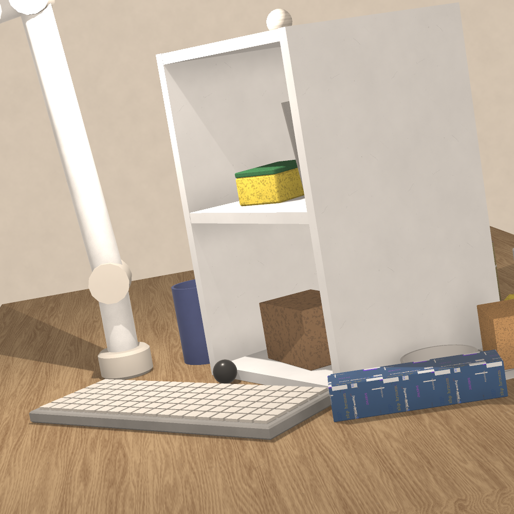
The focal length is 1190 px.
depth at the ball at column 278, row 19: 1.45 m
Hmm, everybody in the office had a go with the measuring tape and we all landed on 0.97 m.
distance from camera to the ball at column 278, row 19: 0.97 m
